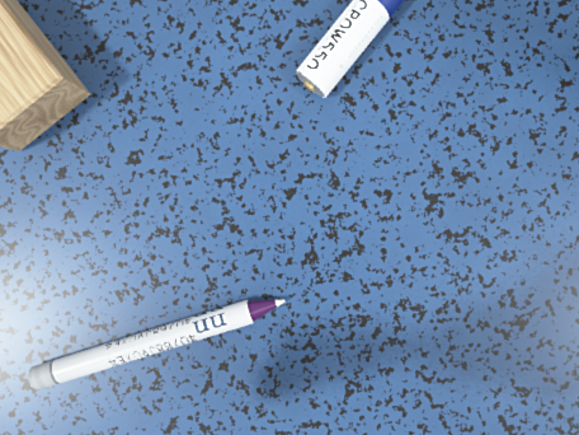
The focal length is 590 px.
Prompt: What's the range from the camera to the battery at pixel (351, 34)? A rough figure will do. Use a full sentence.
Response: The depth at the battery at pixel (351, 34) is 21 cm.

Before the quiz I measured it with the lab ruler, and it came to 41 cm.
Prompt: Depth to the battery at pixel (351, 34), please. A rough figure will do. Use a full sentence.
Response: The depth at the battery at pixel (351, 34) is 41 cm.

